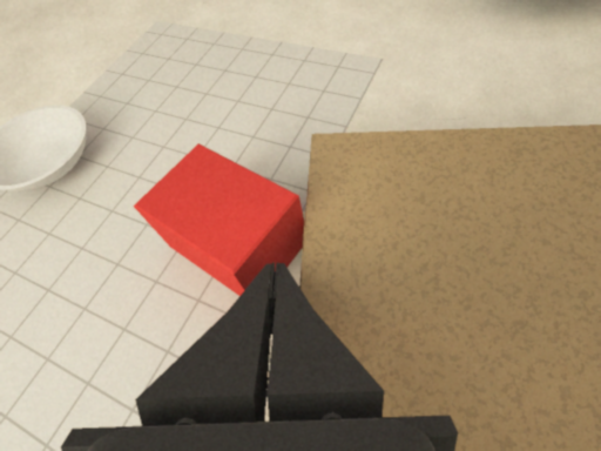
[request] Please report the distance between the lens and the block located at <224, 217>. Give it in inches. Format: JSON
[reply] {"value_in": 6.7}
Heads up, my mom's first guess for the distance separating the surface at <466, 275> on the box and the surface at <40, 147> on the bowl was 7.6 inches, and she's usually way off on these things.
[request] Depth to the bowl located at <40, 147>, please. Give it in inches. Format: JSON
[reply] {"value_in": 10.8}
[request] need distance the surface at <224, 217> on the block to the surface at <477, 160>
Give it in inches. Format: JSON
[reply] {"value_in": 5.2}
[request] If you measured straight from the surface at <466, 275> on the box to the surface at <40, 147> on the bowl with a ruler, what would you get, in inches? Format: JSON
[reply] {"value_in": 11.9}
